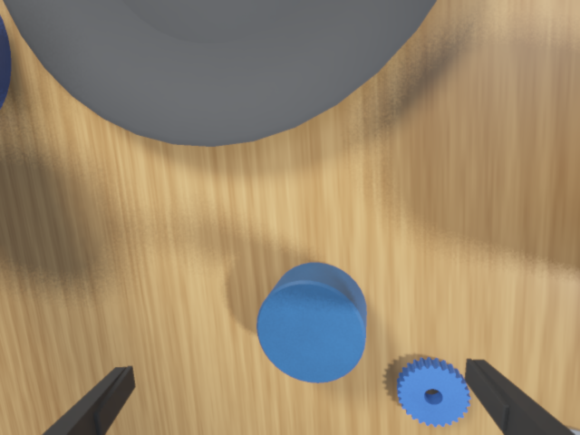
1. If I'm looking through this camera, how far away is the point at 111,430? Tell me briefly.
About 22.4 cm from the camera.
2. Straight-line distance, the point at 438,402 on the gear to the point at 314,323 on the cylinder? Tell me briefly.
Looks like 7.4 cm.
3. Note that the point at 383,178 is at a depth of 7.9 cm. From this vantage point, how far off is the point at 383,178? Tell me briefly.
From what you told me, 7.9 cm.
